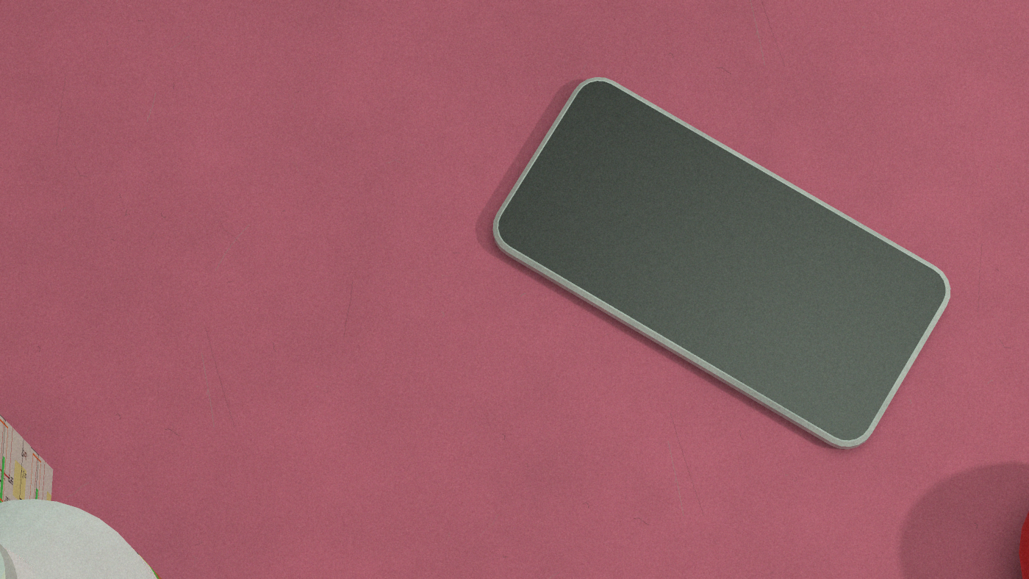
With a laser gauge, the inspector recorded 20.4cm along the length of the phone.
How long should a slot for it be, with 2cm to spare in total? Going by the figure you gave, it's 22.4cm.
